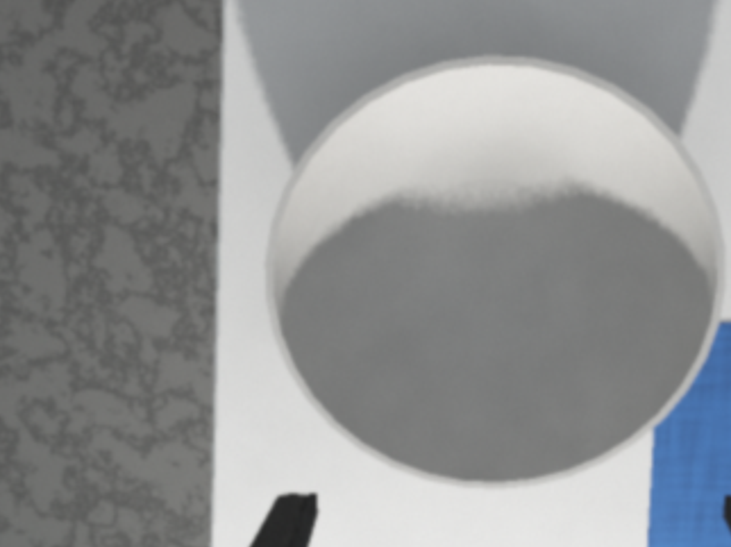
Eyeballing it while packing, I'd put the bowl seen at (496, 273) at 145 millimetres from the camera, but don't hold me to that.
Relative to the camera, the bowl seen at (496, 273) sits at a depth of 304 millimetres.
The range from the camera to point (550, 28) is 274 millimetres.
